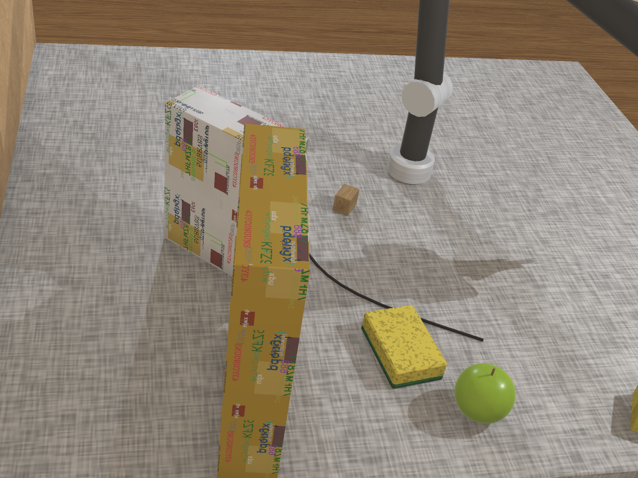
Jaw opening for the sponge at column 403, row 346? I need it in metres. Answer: Looks like 0.068 m.
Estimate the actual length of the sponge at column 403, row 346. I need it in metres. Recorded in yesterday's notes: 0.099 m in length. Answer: 0.099 m.
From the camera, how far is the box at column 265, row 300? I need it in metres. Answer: The depth is 0.633 m.
